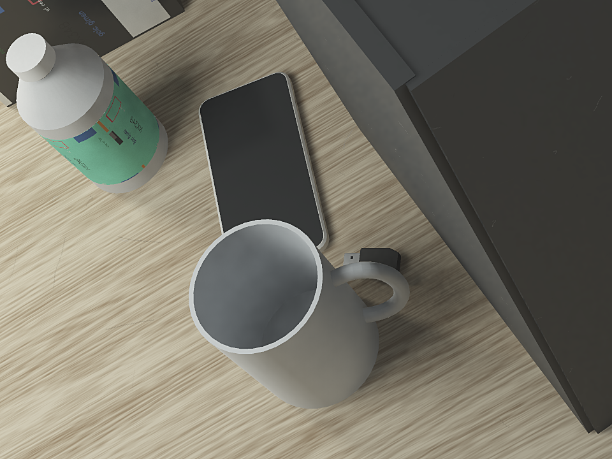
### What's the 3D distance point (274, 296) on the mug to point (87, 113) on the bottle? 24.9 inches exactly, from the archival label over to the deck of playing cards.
A string stretched from point (274, 296) on the mug to point (87, 113) on the bottle would measure 7 inches.

